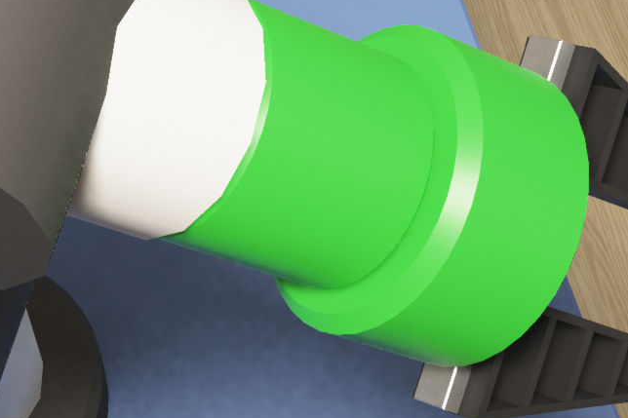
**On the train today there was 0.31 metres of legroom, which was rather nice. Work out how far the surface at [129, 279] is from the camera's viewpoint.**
roughly 1.045 metres

